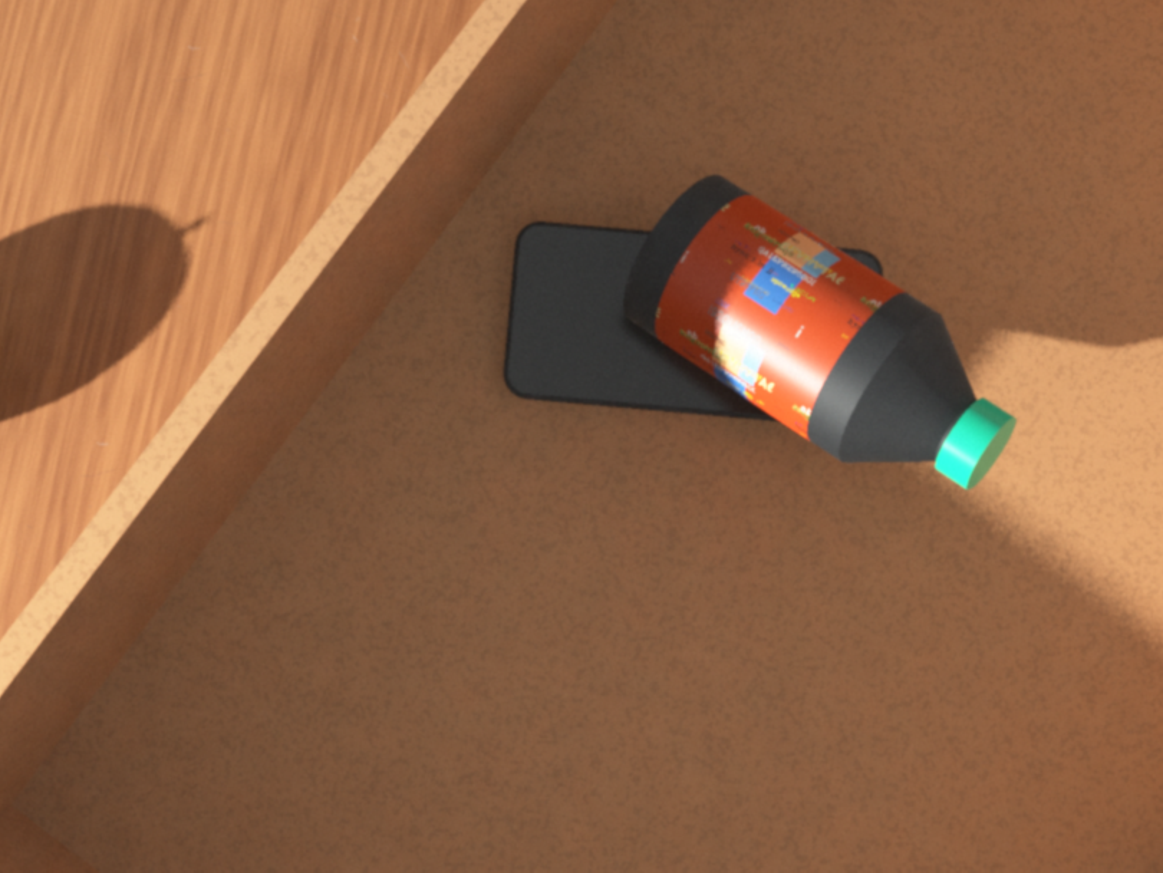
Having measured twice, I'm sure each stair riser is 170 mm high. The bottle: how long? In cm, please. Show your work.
Depth ≈ 75.1 cm
Opposite edges: (654, 230), (996, 458)
Span in pixels = √((996 − 654)² + (458 − 230)²) = 411 px
Focal length ≈ 2140 px
True span = depth × span in pixels ÷ focal length = 75.1 × 411 ÷ 2140 = 14.4 cm
